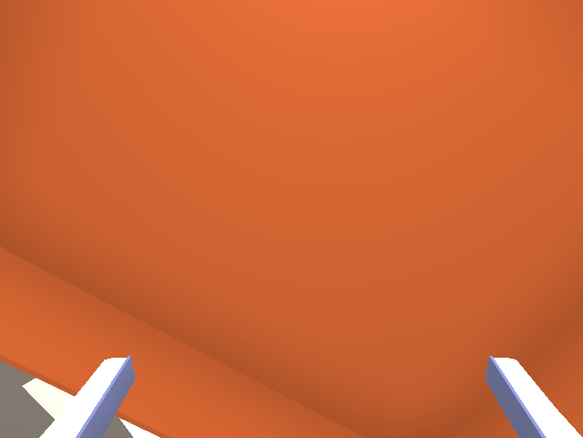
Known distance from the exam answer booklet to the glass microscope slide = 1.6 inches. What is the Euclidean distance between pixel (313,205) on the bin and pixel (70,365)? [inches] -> 4.8 inches
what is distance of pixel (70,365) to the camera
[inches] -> 6.5 inches
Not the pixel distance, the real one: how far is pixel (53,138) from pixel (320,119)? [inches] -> 4.8 inches
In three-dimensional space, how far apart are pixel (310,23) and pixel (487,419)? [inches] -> 8.5 inches
